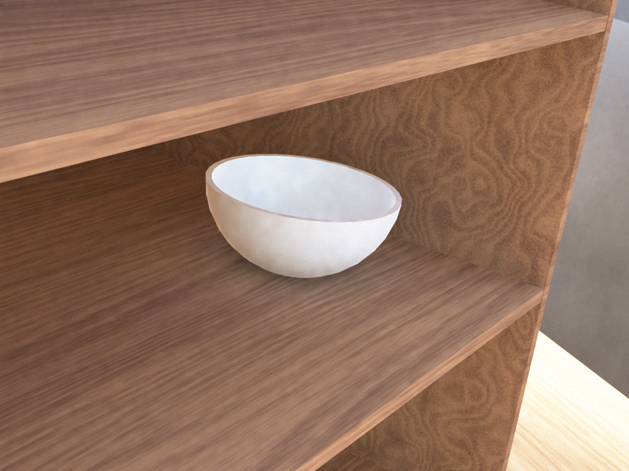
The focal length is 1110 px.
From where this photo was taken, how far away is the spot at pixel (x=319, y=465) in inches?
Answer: about 15.4 inches
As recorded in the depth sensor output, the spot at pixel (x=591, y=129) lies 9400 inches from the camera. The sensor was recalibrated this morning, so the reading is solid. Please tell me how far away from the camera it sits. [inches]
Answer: 9400 inches can't be right. It looks like about 39.3 inches.
